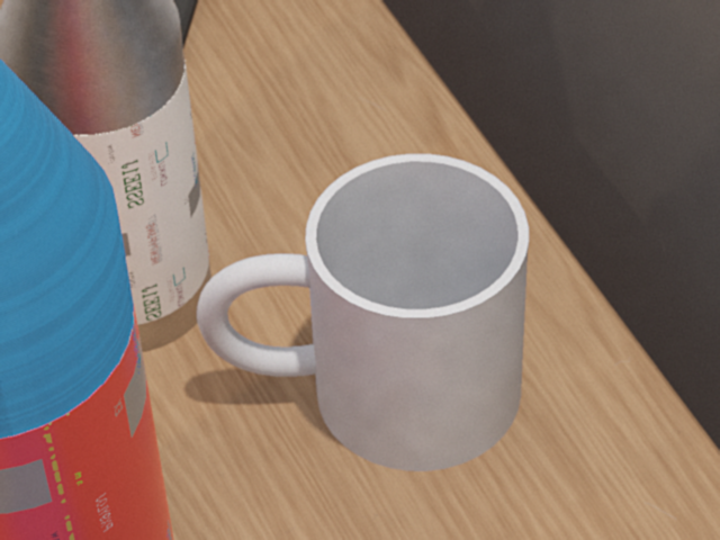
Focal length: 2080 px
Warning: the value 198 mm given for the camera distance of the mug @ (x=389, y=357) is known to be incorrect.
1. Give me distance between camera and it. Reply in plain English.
Roughly 637 mm.
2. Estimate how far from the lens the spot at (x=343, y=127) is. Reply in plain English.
It's about 787 mm away.
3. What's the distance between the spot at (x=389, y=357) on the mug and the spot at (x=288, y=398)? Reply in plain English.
My estimate is 74 mm.
